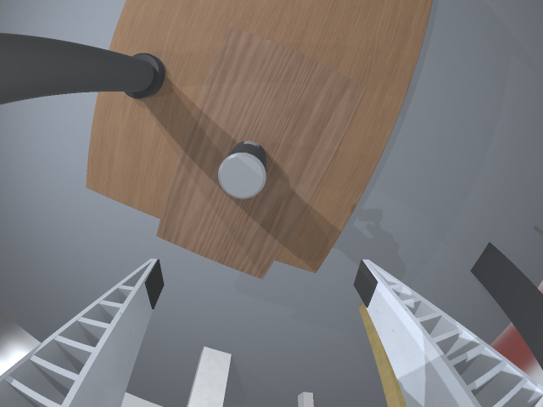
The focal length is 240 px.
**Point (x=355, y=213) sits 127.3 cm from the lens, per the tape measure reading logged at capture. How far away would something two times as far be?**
254.6 cm

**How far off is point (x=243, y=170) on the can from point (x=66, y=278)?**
229.7 cm

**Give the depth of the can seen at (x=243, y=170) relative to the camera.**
31.4 cm

